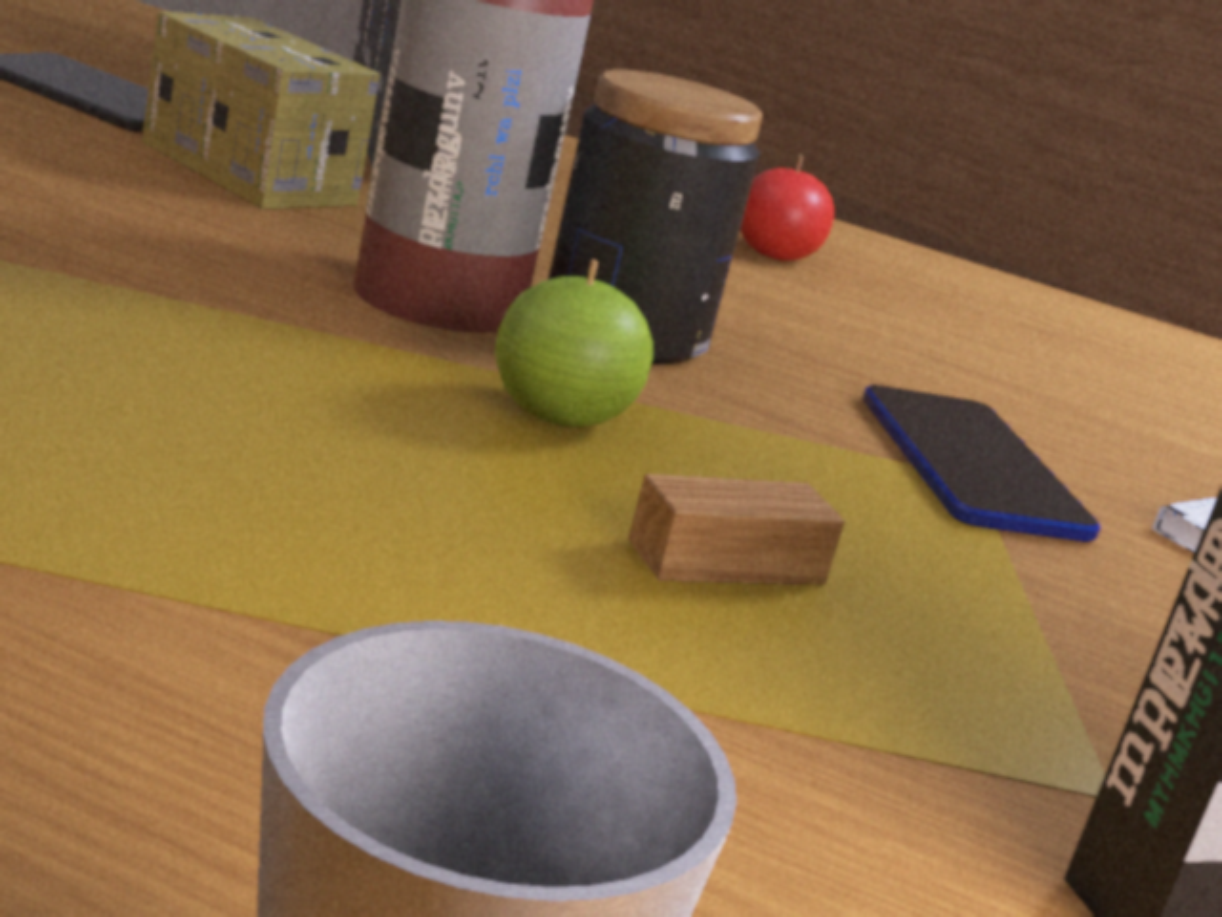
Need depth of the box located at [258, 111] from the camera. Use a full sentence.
The depth of the box located at [258, 111] is 35.5 inches.
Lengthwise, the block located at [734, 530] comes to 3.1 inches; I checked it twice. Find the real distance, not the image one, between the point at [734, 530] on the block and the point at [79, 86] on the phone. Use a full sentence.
The point at [734, 530] on the block and the point at [79, 86] on the phone are 25.3 inches apart.
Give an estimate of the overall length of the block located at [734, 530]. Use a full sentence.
The overall length of the block located at [734, 530] works out to 3.1 inches.
